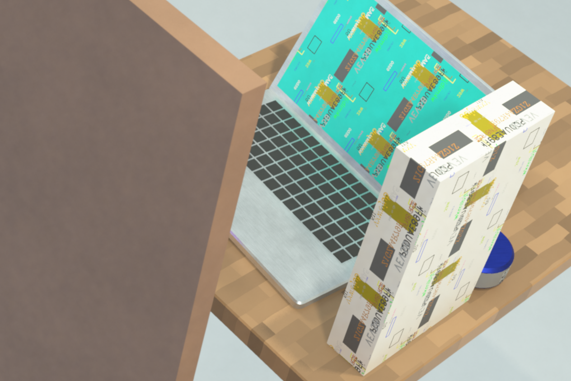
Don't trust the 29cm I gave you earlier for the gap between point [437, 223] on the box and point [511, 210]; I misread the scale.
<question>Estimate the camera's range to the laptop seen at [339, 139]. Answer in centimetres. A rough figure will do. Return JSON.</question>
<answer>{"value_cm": 159}</answer>
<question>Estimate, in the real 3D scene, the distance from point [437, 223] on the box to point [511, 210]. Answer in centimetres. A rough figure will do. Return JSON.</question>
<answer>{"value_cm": 40}</answer>
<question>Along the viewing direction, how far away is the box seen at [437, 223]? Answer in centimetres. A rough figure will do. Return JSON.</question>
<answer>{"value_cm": 122}</answer>
